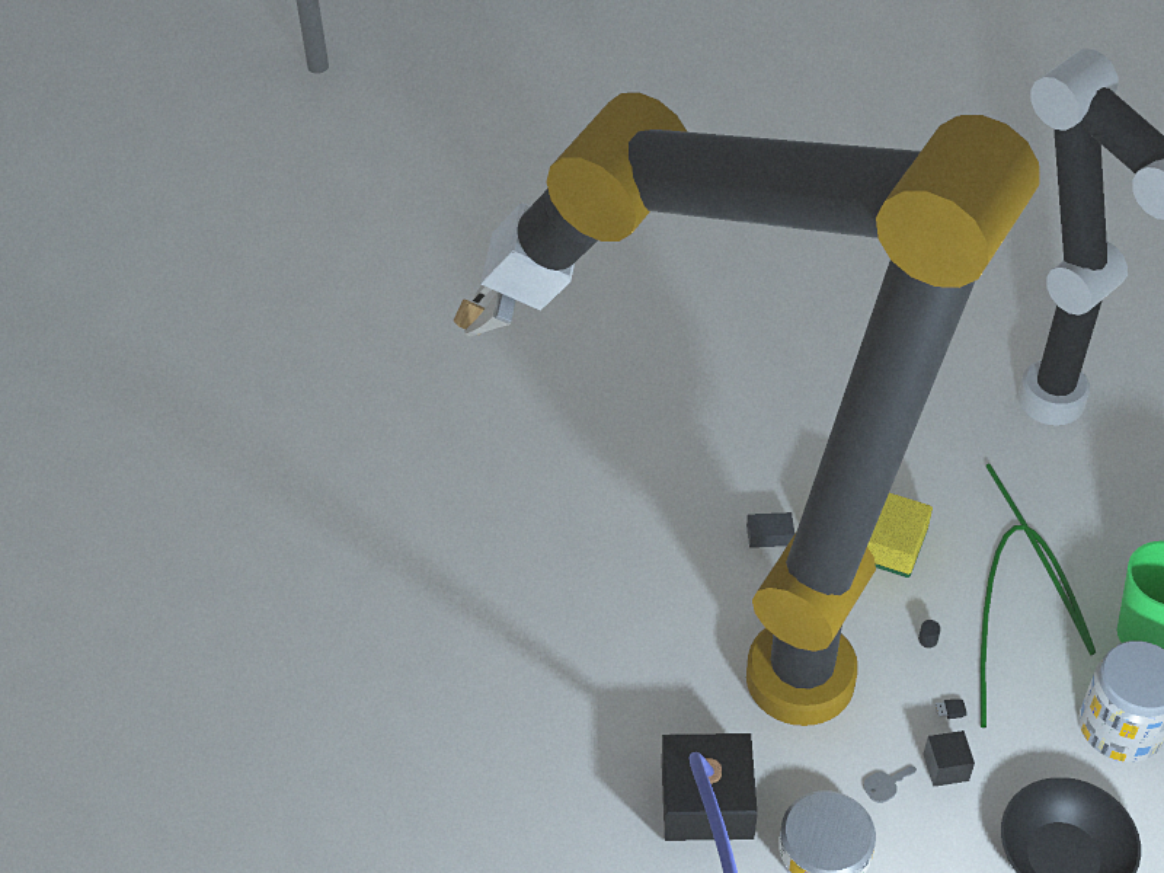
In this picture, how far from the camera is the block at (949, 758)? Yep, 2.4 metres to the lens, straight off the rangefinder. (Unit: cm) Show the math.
Depth = 240.0 cm (from the question)
There's nothing to calculate: the depth is 240.0 cm.
